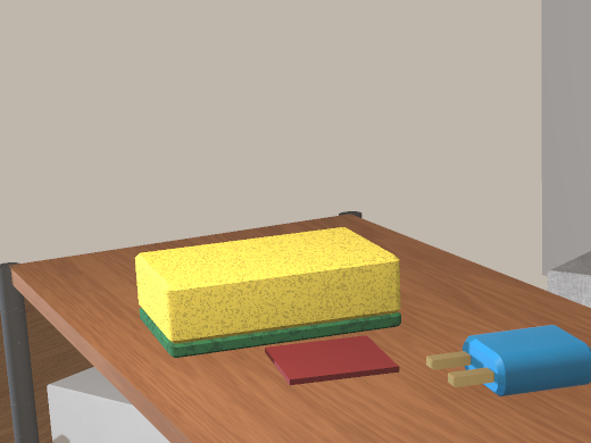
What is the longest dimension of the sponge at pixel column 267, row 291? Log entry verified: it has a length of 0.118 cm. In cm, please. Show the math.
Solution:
0.118 cm can't be right, so I'll go by the picture.
Depth ≈ 63.0 cm
Endpoints: (141, 307), (399, 274)
Apparent size = √((399 - 141)² + (307 - 274)²) = 260 px
Focal length ≈ 1400 px
Actual size = depth · apparent size / focal length = 63.0 · 260 / 1400 = 11.7 cm
